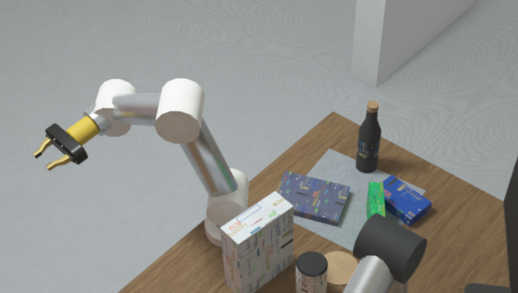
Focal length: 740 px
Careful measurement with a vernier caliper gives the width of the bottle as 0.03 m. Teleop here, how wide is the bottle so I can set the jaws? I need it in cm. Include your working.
Real size: about 3.0 cm (given)
No estimate is needed, so the answer is 3.0 cm.
